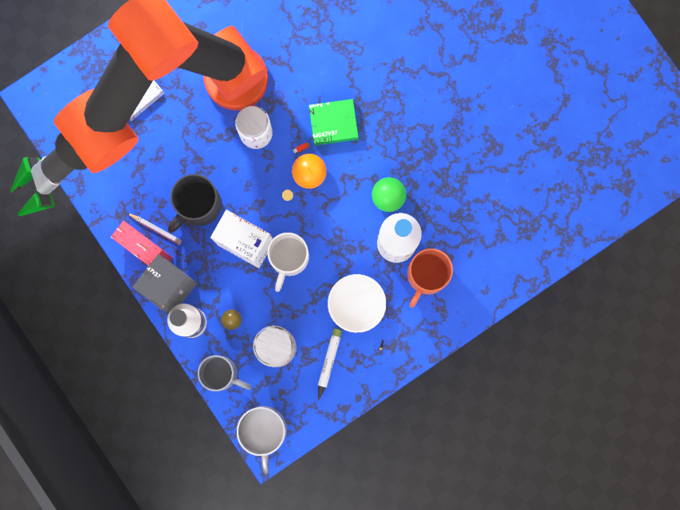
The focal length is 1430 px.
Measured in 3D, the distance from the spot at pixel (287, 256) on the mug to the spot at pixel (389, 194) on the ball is 0.24 metres.
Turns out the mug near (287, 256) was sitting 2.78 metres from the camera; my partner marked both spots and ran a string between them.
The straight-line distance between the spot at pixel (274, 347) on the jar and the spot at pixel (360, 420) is 0.81 metres.
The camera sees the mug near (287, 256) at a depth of 2.78 metres.
